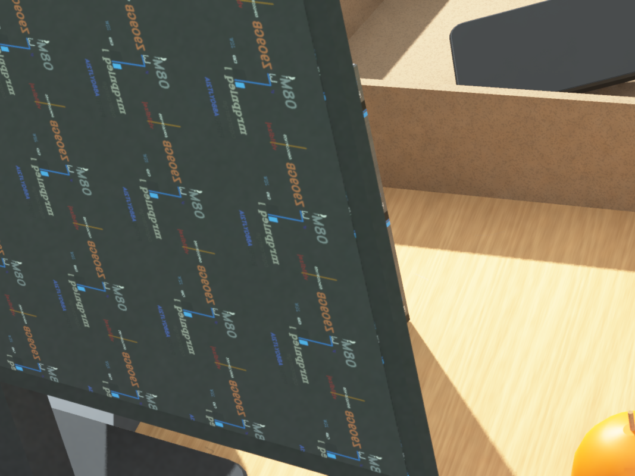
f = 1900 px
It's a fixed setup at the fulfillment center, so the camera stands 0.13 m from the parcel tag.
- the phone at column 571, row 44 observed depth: 1.24 m
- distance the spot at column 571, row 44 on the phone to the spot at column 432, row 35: 0.15 m
